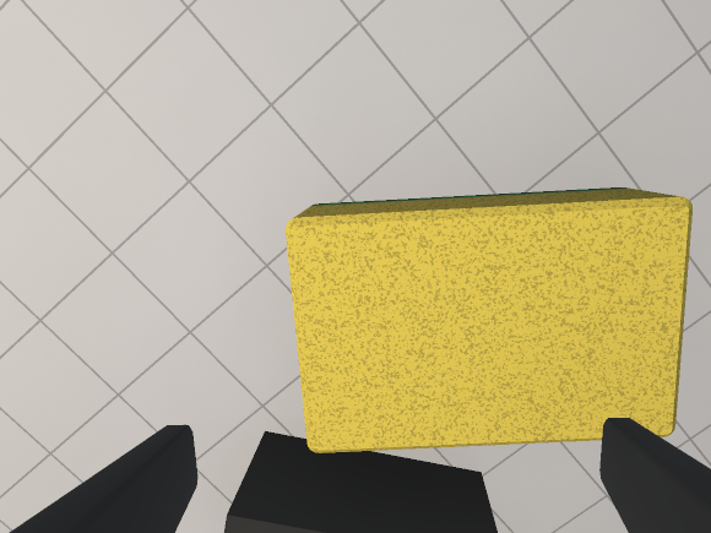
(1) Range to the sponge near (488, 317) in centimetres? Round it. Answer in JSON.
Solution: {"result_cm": 14}
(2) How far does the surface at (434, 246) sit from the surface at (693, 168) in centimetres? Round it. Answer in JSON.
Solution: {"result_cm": 9}
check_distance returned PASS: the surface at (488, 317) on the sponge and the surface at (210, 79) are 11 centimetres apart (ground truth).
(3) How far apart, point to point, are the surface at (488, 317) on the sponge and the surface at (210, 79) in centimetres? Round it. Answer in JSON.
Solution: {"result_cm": 11}
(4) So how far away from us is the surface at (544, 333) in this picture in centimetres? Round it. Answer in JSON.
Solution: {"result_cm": 14}
